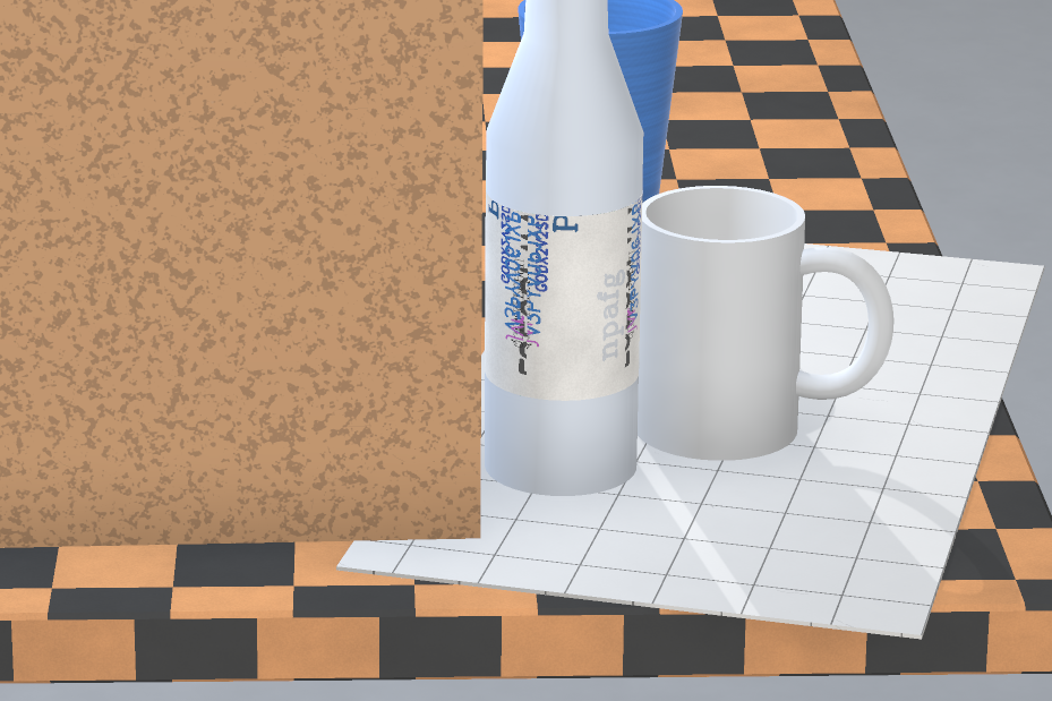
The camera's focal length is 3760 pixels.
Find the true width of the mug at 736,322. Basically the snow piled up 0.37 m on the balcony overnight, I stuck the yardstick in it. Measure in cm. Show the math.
Depth ≈ 148.0 cm
Edges: (639, 321), (893, 327)
Size in the image = √((893 − 639)² + (327 − 321)²) = 254 px
Actual size = depth × size in the image ÷ focal length = 148.0 × 254 ÷ 3760 = 10.0 cm
